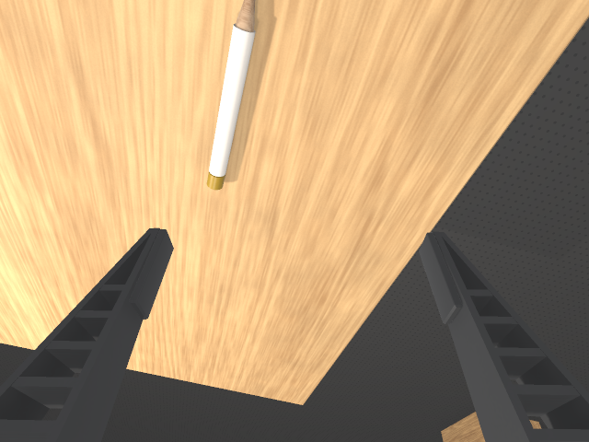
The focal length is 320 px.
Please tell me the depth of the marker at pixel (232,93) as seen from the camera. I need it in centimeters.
18.3

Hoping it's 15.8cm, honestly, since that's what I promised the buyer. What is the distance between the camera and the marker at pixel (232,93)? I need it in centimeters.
18.3

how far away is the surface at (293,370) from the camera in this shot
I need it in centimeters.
41.7

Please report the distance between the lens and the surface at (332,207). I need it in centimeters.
24.3

